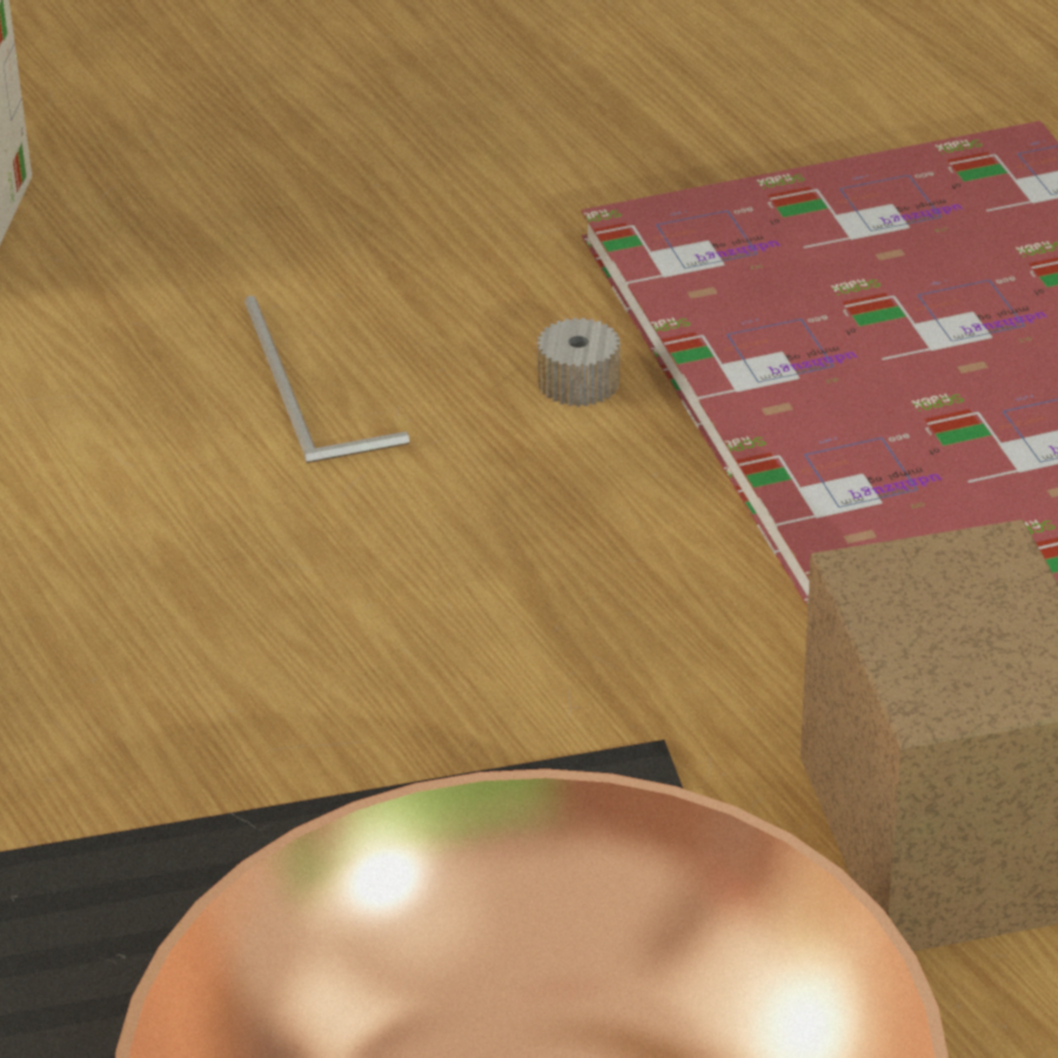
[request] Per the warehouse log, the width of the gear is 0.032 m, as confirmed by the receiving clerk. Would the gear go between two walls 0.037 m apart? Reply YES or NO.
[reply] YES.
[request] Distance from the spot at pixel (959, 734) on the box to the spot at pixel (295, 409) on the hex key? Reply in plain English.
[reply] It comes to 0.377 m.
